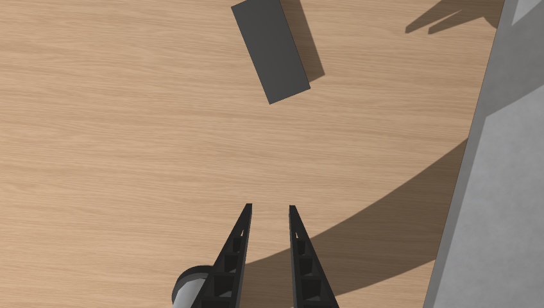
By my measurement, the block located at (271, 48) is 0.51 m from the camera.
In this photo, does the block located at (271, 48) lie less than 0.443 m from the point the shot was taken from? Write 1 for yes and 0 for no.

0

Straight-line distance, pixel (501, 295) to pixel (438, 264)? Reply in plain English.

Between pixel (501, 295) and pixel (438, 264), the distance is 0.457 m.

